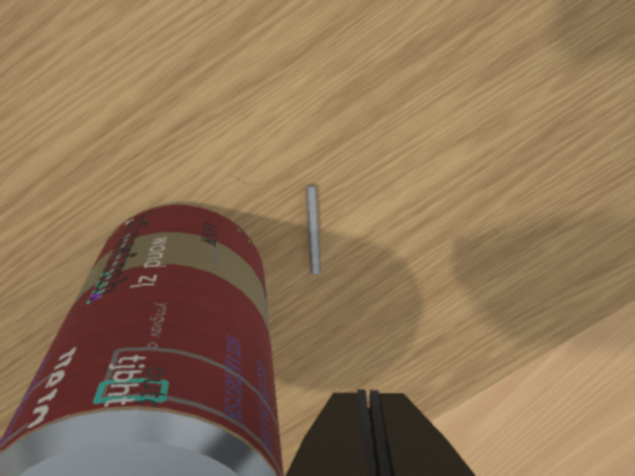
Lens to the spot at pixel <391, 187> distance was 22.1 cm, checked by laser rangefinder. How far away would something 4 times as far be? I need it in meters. 0.884 m
